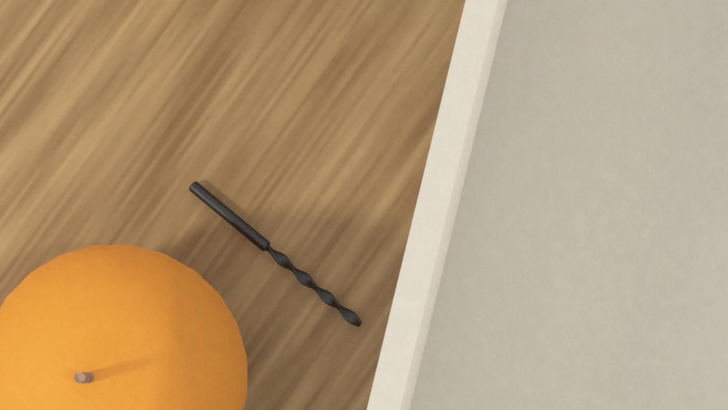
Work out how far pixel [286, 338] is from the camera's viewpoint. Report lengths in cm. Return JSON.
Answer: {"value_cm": 44}
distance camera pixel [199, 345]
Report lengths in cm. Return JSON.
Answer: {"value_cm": 39}
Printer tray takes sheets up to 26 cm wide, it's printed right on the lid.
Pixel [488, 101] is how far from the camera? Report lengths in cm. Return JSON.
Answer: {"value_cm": 44.1}
